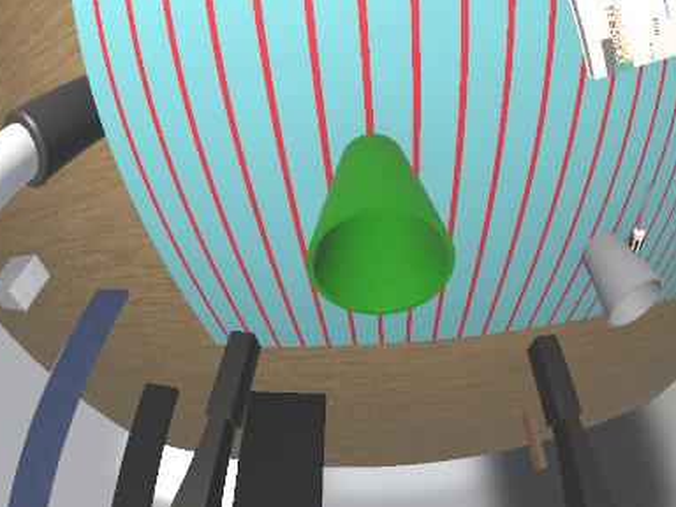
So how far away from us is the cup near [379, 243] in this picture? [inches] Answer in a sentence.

In camera coordinates, the cup near [379, 243] has a depth of 7.8 in.

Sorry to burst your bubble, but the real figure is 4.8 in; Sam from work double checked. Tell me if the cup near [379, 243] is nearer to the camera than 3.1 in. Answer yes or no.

no

